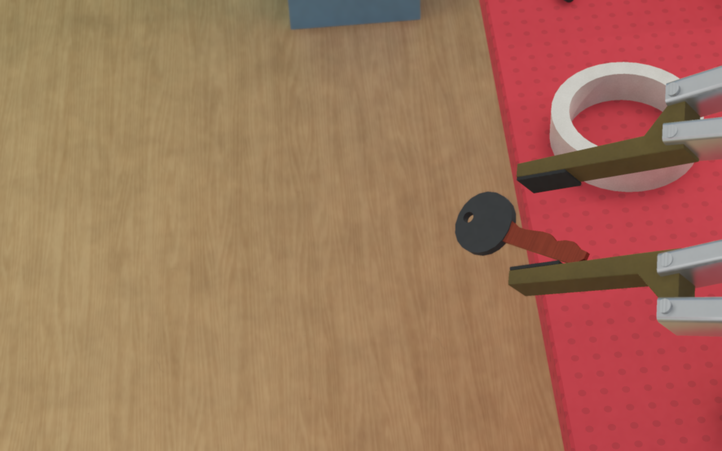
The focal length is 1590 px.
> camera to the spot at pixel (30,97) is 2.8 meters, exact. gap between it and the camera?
2.8 meters
